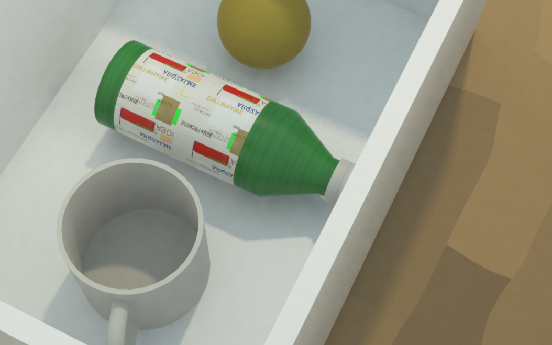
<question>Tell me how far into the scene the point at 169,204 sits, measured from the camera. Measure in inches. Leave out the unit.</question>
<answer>23</answer>
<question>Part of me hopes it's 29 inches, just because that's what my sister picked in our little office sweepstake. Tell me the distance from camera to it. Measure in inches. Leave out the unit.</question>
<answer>23</answer>
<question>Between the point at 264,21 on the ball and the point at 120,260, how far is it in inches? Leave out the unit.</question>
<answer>7</answer>
